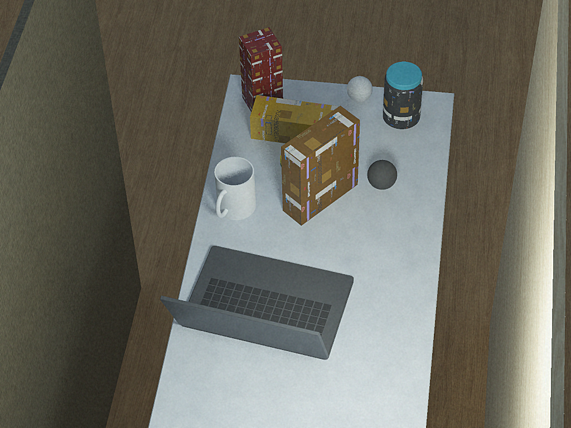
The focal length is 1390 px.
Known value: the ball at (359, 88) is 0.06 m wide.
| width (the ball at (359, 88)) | 0.06 m |
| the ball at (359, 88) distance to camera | 3.32 m |
